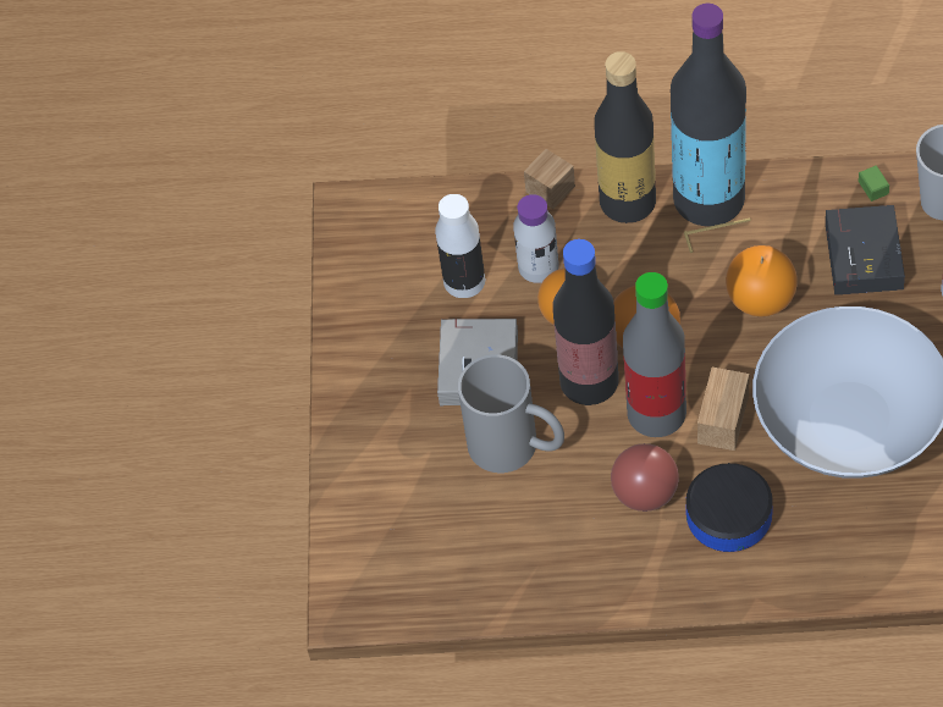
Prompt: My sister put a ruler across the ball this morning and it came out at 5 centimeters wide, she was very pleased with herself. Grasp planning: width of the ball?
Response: 5 centimeters

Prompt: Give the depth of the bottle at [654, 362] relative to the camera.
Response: around 202 centimeters

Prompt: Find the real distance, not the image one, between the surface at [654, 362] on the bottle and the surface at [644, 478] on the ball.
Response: around 9 centimeters

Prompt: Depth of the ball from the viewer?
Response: around 204 centimeters

